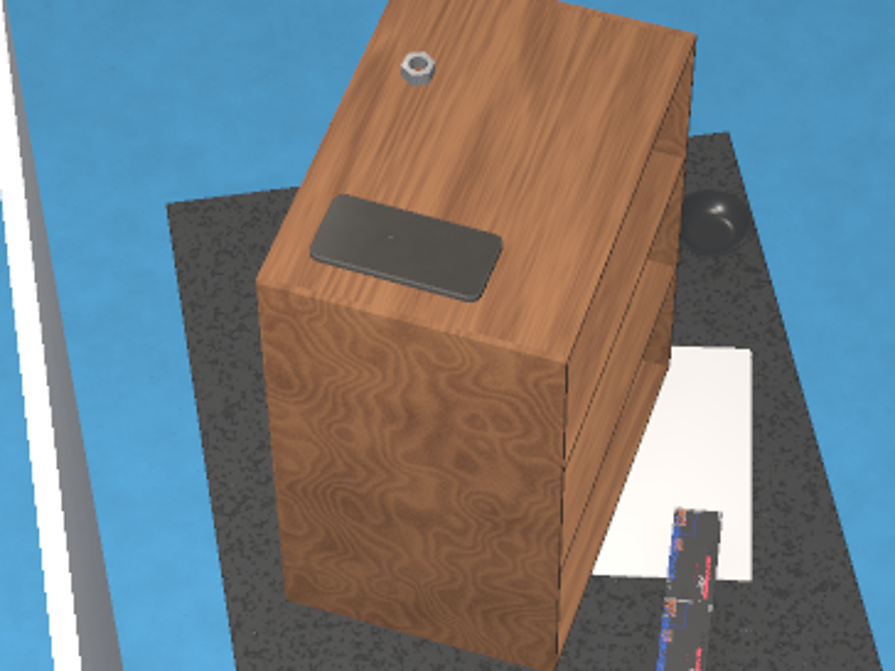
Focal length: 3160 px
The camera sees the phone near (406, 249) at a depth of 2.6 meters.
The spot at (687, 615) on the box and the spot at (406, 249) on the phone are 0.51 meters apart.
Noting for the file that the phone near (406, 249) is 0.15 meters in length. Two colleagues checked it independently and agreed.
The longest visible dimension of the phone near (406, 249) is 0.15 meters.
